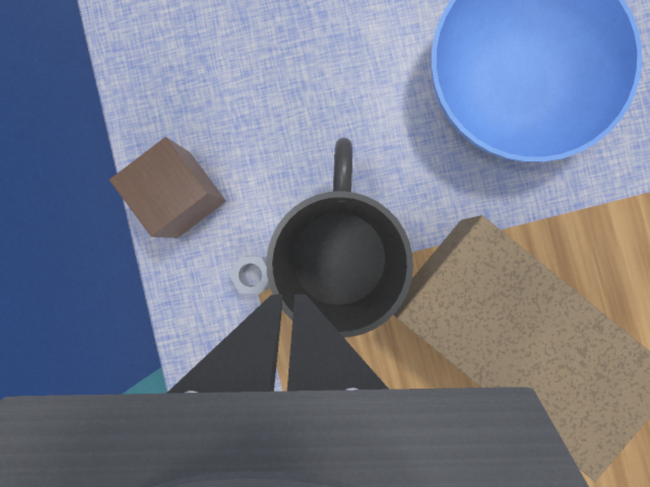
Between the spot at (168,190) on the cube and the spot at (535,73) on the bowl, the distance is 10.5 in.
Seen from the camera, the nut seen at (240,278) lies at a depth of 11.9 in.
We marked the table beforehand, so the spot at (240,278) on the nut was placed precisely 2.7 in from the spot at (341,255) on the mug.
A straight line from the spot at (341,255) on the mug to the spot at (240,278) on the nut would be 2.7 in long.
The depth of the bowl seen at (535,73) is 11.1 in.
